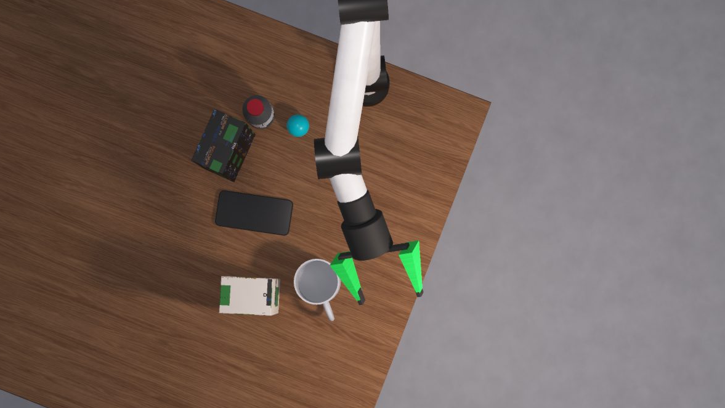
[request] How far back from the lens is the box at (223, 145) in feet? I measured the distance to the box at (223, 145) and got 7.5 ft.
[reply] 7.5 ft.
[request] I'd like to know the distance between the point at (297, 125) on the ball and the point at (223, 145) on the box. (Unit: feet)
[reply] 0.7 ft.
